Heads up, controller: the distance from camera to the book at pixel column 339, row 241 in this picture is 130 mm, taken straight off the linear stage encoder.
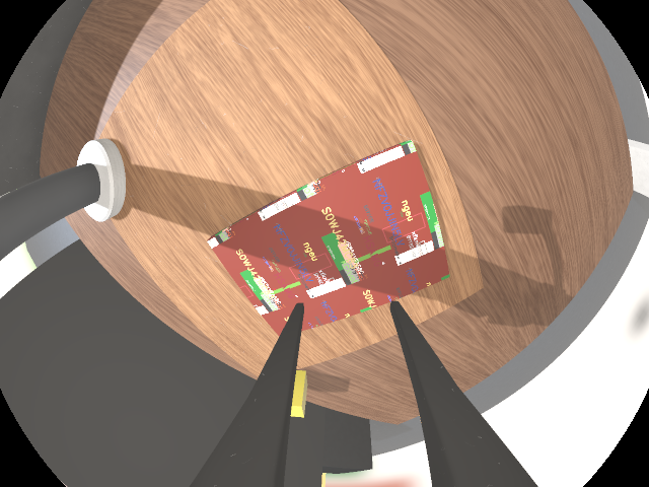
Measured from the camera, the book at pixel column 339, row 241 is 130 mm away.
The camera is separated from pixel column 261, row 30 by 83 mm.
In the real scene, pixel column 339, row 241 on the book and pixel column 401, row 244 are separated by 38 mm, point to point.
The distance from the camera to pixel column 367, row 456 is 1062 mm.
